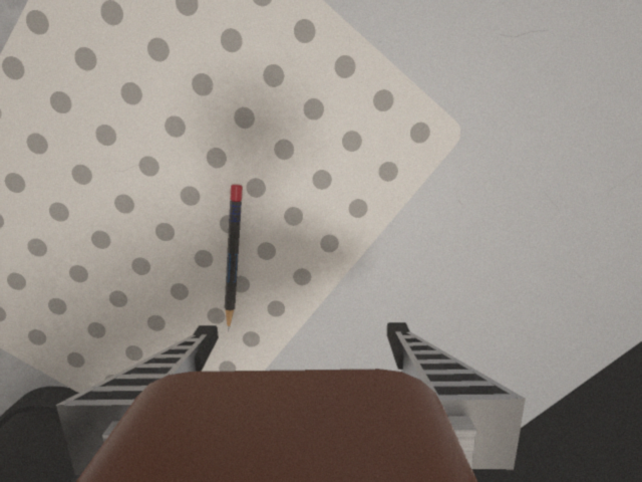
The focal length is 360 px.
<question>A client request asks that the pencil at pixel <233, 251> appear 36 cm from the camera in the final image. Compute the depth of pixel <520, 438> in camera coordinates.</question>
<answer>Approx. 54.3 cm</answer>
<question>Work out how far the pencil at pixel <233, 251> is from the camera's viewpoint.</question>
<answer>Approx. 27.4 cm</answer>
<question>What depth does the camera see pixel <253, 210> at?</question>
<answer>Approx. 27.5 cm</answer>
